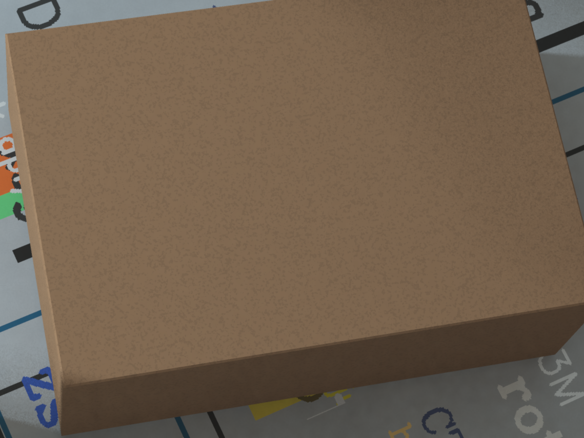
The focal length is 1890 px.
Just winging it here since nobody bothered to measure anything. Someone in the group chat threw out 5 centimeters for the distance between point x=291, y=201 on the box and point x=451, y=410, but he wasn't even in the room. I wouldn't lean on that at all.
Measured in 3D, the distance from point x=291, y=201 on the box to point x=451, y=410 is 14 centimeters.
